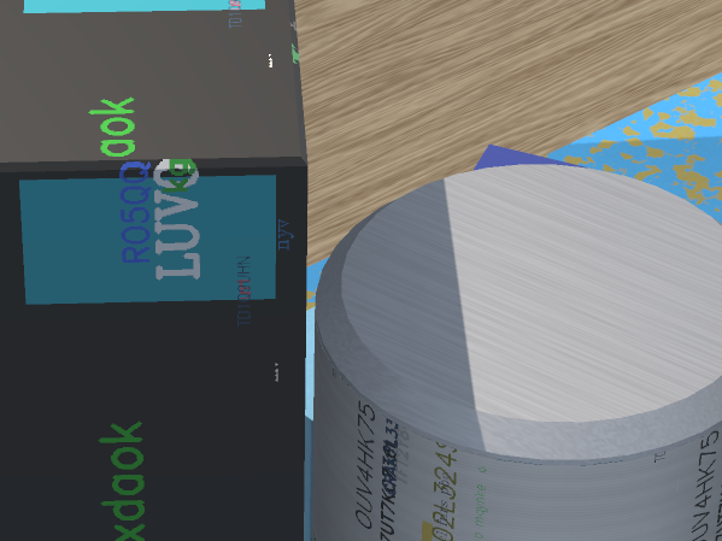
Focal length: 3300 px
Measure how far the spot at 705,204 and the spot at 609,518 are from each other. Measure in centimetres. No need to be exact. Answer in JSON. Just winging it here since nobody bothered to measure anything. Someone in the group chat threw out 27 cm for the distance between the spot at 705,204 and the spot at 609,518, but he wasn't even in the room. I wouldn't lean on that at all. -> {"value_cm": 23}
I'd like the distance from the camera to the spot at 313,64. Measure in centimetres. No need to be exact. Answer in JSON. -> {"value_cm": 195}
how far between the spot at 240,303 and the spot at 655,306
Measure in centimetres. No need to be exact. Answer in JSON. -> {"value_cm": 14}
